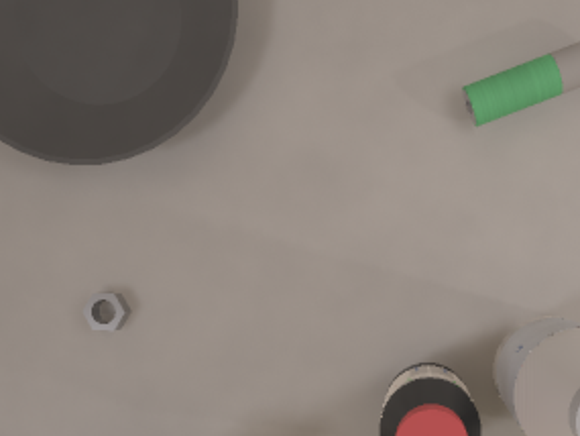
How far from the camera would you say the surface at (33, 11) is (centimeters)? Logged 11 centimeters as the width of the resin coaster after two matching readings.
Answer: It's roughly 43.4 centimeters from the lens.
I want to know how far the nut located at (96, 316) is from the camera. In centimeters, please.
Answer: Depth: 41.7 centimeters.
